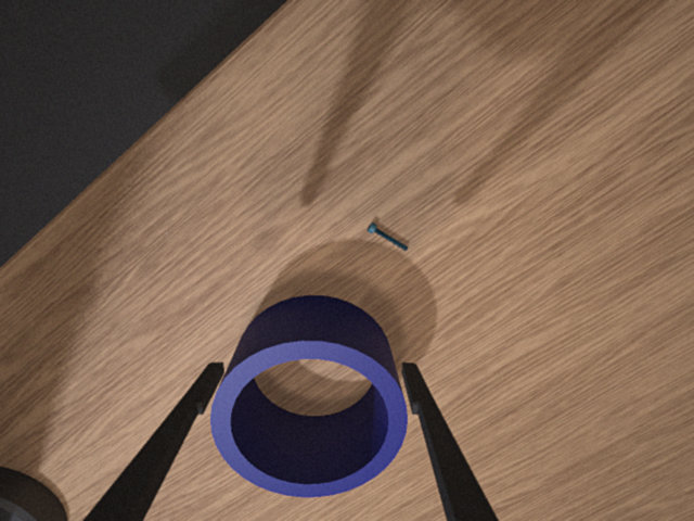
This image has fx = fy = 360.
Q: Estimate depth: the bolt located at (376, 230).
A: Approximately 188 mm.
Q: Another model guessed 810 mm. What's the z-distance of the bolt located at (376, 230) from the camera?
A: 188 mm.
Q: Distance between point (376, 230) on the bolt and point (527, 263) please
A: I get 89 mm.
